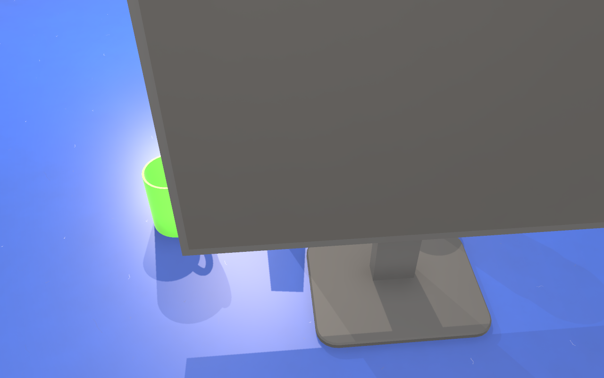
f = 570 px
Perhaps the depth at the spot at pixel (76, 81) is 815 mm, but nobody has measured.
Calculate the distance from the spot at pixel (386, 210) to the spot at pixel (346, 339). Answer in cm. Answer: about 16.6 cm
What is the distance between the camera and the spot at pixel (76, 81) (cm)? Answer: about 112.2 cm
